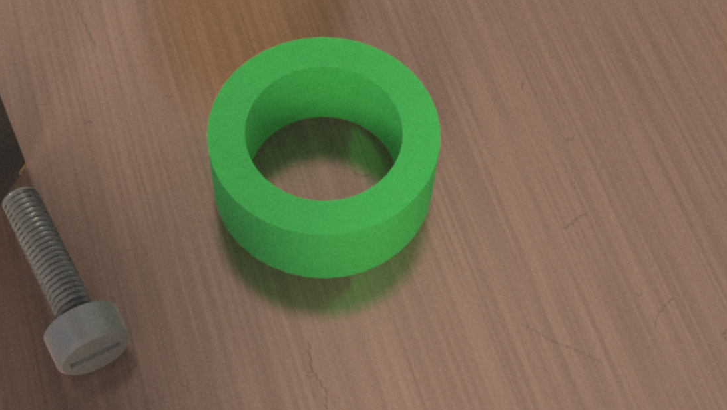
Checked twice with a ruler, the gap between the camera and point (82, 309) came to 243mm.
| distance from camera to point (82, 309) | 243mm. |
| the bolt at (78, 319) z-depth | 242mm. |
